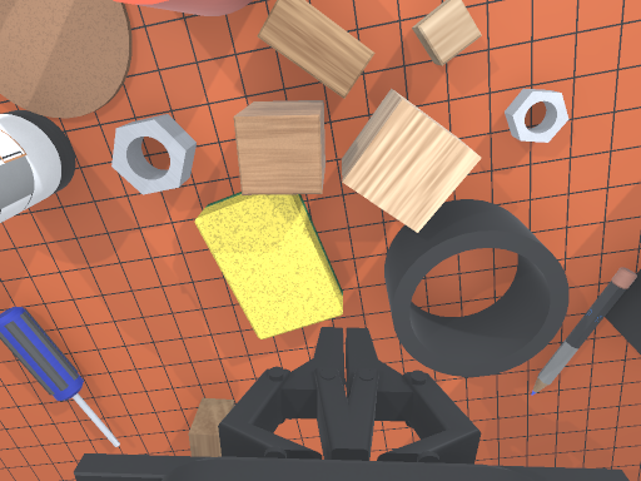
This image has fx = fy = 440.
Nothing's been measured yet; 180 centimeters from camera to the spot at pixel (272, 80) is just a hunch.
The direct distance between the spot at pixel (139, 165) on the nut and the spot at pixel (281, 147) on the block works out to 10.1 centimeters.
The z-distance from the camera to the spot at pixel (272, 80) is 24.3 centimeters.
